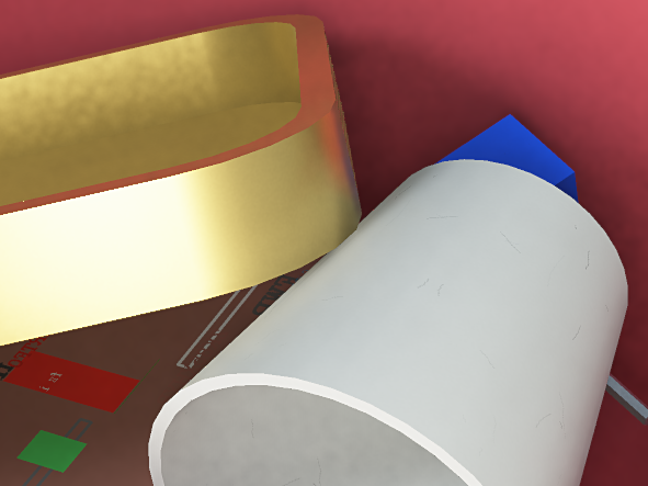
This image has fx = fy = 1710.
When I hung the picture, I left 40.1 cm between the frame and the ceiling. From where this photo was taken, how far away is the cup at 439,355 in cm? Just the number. 33.6
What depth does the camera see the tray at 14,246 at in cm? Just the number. 35.9
